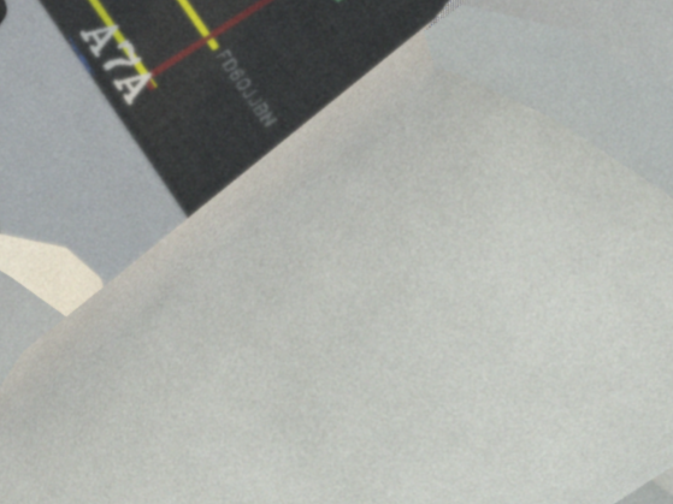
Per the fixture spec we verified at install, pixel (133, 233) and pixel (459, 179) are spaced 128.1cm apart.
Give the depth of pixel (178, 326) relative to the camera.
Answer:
About 37.7cm
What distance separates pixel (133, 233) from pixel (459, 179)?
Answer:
128.1cm
